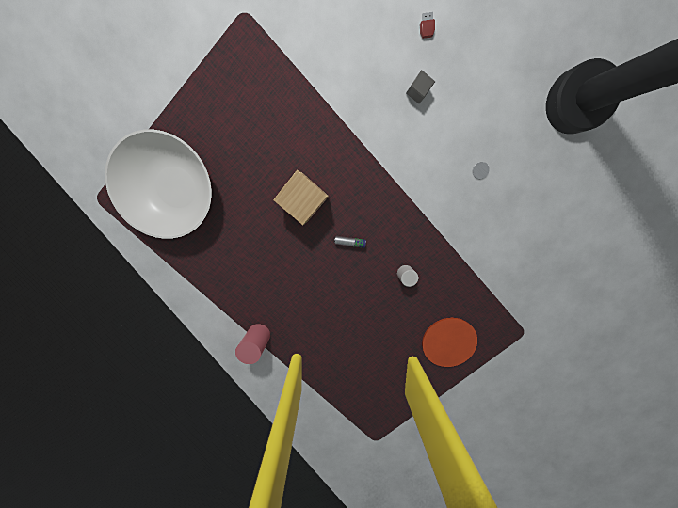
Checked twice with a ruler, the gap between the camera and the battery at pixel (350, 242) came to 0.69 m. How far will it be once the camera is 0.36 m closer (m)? 0.33
